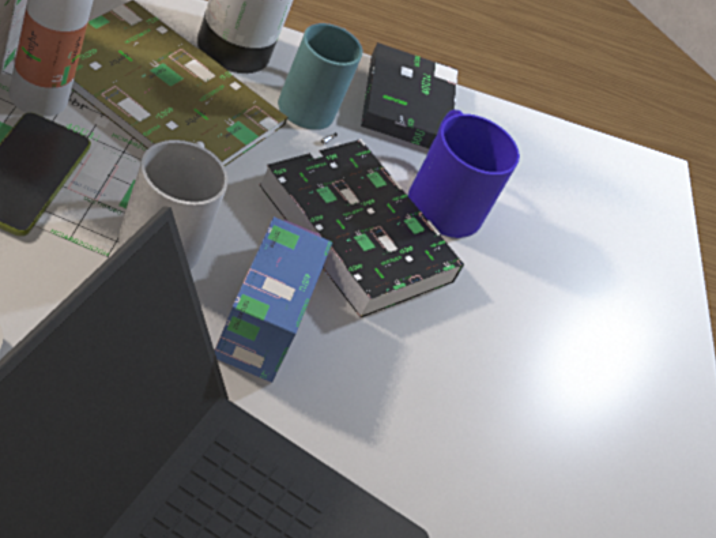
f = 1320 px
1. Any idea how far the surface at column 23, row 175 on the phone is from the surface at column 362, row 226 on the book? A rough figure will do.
13 inches.
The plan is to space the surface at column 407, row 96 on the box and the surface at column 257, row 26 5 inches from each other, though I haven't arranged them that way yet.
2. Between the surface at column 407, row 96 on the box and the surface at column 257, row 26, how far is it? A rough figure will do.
8 inches.
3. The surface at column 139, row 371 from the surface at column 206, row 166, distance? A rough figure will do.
10 inches.
